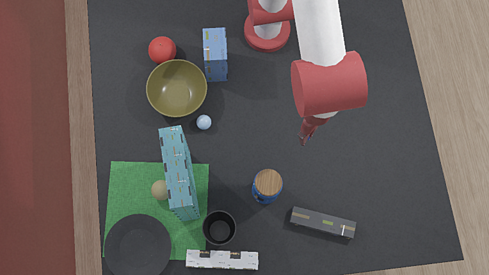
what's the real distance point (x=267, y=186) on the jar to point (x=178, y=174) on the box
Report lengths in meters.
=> 0.26 m
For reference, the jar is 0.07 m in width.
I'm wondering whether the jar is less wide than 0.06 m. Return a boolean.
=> False
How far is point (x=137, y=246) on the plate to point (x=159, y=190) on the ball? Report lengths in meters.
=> 0.16 m
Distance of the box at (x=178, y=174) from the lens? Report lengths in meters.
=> 1.21 m
